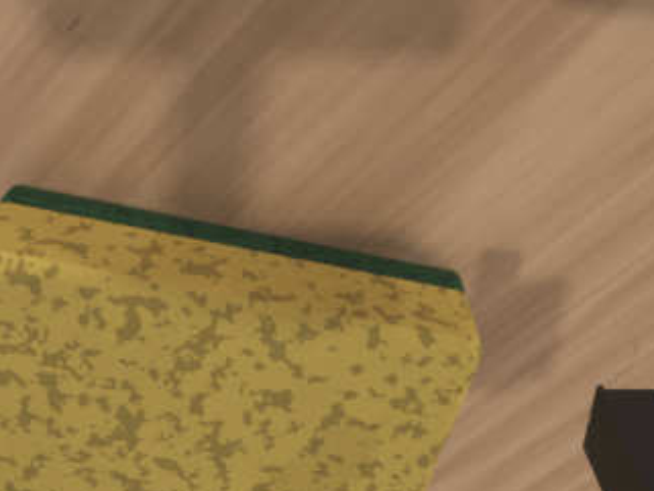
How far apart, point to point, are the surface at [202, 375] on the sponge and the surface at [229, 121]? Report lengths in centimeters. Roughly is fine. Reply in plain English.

Measured point to point, the surface at [202, 375] on the sponge and the surface at [229, 121] are 5 centimetres apart.

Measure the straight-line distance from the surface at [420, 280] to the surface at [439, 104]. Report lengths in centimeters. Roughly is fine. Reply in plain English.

The surface at [420, 280] and the surface at [439, 104] are 4 centimetres apart.

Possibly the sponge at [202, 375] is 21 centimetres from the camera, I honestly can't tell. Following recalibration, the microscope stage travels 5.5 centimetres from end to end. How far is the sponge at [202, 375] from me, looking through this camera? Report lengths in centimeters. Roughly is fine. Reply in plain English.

Seen from the camera, the sponge at [202, 375] lies at a depth of 14 centimetres.

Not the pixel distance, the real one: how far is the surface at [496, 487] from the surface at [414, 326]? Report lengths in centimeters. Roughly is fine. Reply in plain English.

Between the surface at [496, 487] and the surface at [414, 326], the distance is 8 centimetres.

